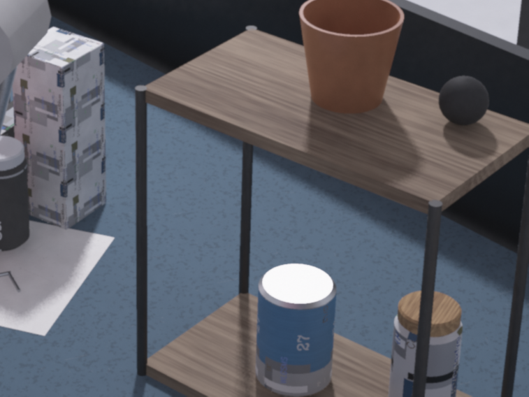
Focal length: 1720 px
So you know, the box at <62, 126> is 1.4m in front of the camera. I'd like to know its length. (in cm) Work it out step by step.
Distance ≈ 140.0 cm (from the question)
Endpoints: (57, 28), (60, 227)
Span in the image = √((60 − 57)² + (227 − 28)²) = 199 px
Real span = distance × span in the image ÷ focal length = 140.0 × 199 ÷ 1720 = 16.2 cm
